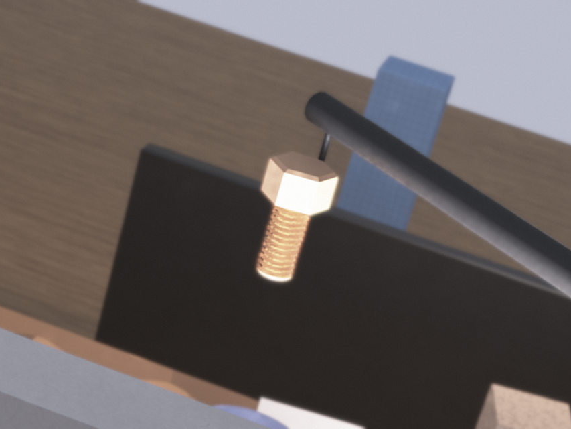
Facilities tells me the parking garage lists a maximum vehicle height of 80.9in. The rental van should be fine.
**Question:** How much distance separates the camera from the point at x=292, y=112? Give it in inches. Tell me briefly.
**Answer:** About 194.9in.

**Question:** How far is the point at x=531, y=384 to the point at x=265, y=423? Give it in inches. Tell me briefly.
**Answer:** approx 56.7in

